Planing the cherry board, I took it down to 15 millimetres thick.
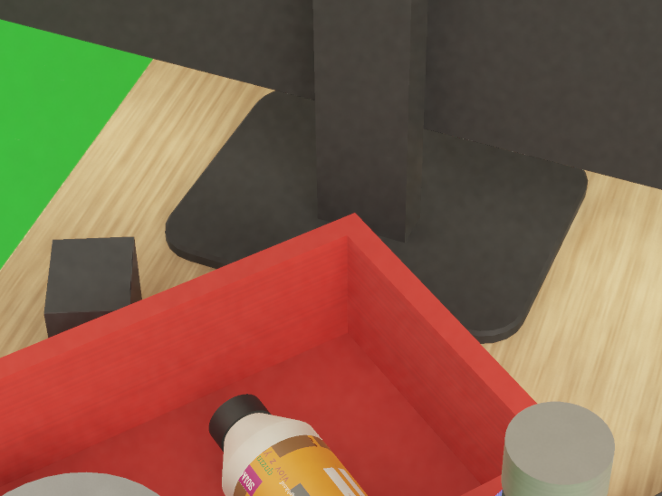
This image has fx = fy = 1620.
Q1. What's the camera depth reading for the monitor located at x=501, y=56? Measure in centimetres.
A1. 85.5

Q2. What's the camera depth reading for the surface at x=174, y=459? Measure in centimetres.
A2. 82.4

